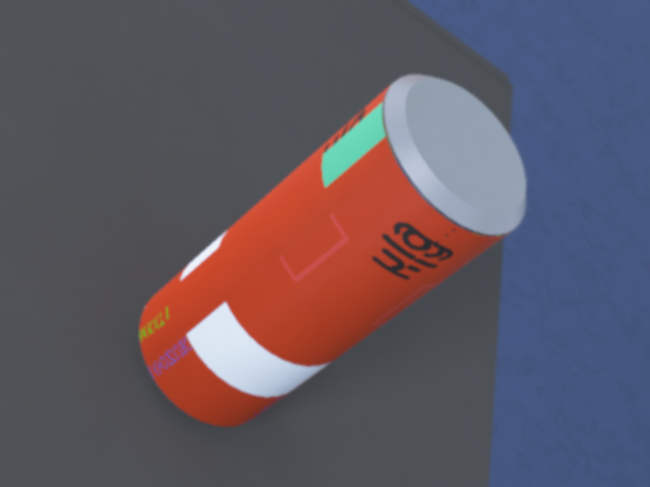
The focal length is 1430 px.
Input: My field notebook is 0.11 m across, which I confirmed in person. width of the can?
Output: Roughly 0.052 m
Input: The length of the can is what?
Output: Roughly 0.138 m
